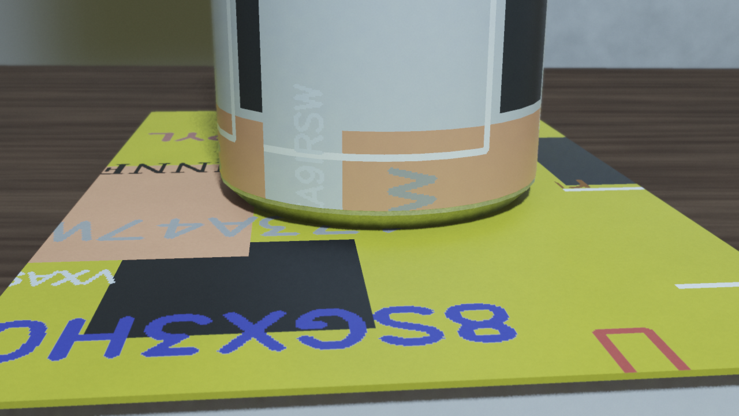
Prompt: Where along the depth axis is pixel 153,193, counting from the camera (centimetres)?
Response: It's about 18.7 cm away.

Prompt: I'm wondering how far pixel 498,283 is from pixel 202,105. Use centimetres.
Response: Approximately 25.9 cm.

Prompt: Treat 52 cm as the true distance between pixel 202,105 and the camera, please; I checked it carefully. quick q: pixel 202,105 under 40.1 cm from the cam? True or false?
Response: False.

